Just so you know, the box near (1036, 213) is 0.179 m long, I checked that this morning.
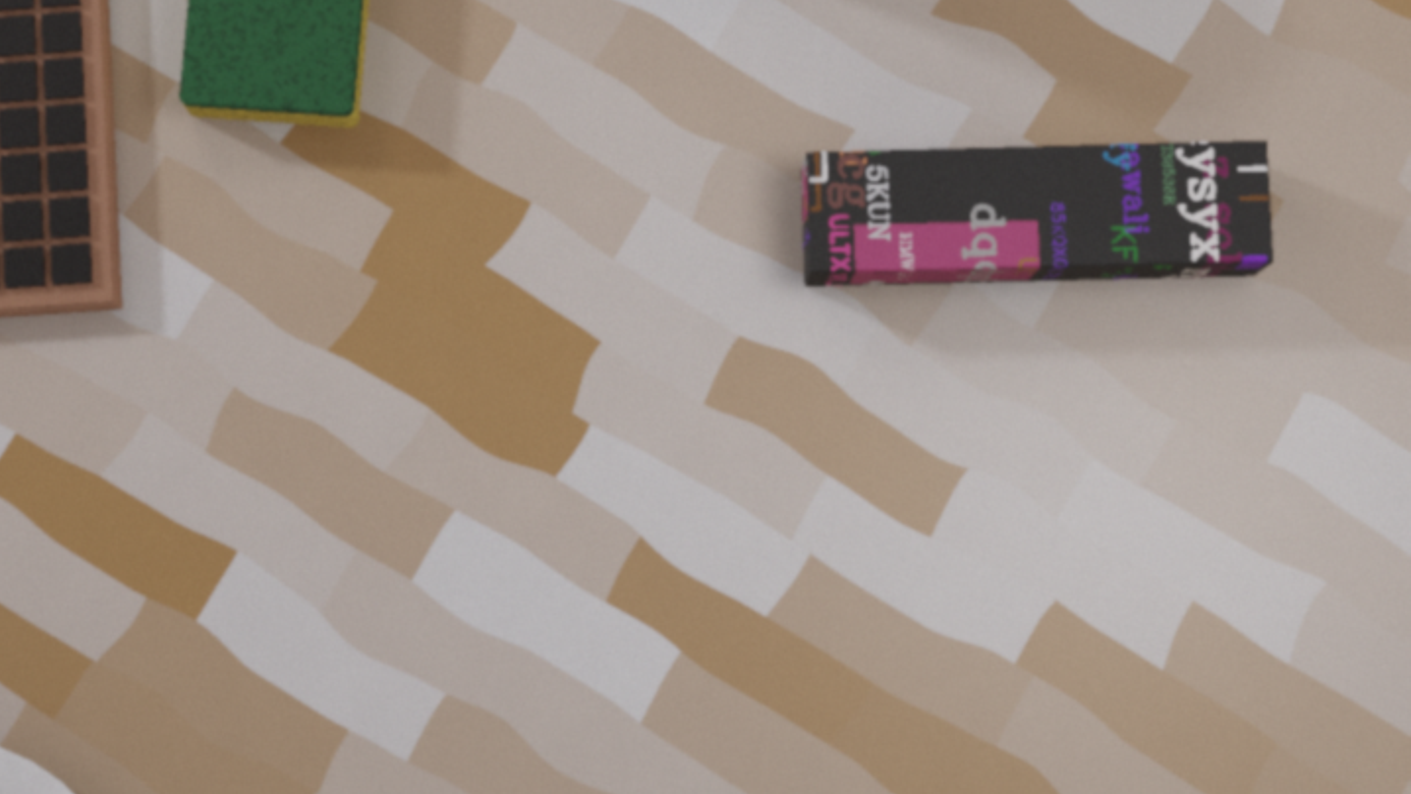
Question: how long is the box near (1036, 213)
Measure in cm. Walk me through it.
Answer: Physical size = 17.9 cm (your figure)
So the length is 17.9 cm.
